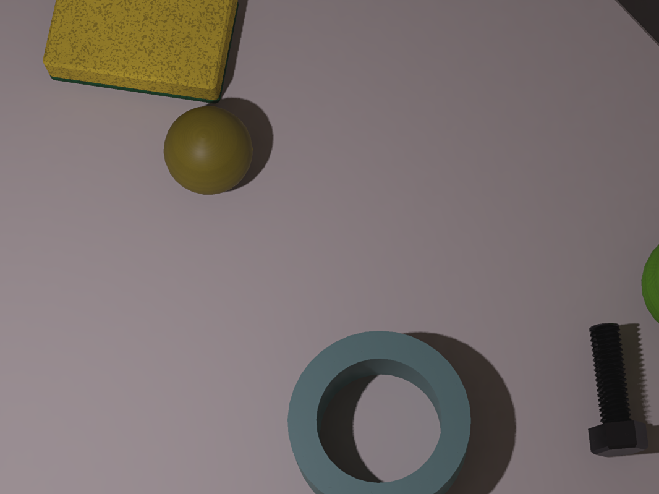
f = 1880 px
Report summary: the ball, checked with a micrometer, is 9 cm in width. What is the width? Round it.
The answer is 9 cm.
